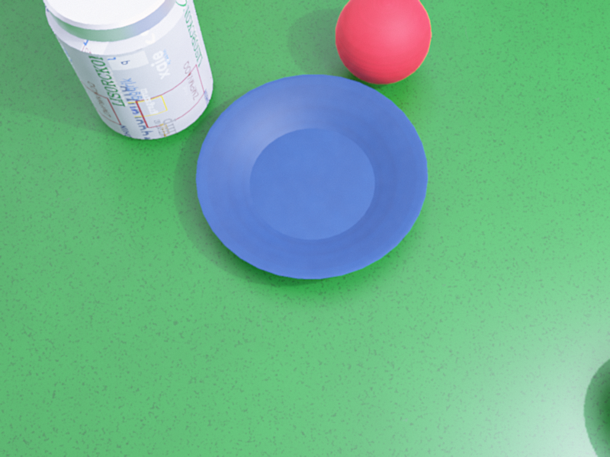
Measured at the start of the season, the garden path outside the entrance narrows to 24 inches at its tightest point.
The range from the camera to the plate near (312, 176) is 19 inches.
